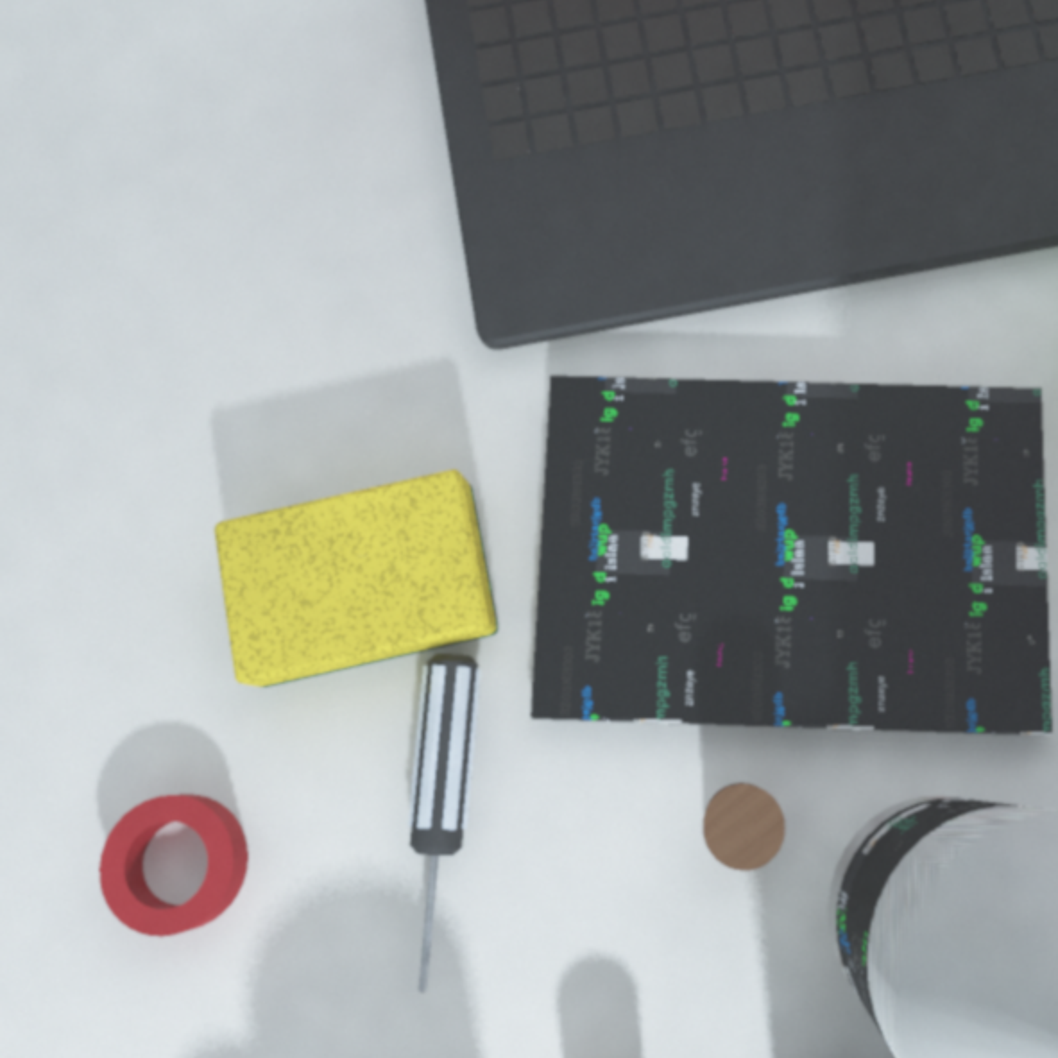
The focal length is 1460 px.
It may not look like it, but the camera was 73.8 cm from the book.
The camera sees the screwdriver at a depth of 70.4 cm.
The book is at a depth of 73.8 cm.
